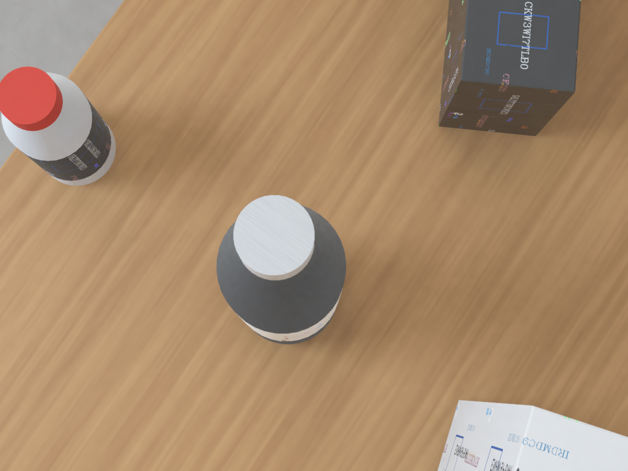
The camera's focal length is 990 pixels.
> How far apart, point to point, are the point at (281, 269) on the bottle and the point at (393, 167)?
About 256 mm.
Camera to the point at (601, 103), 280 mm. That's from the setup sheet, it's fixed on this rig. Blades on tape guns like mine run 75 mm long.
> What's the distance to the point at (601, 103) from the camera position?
280 mm.
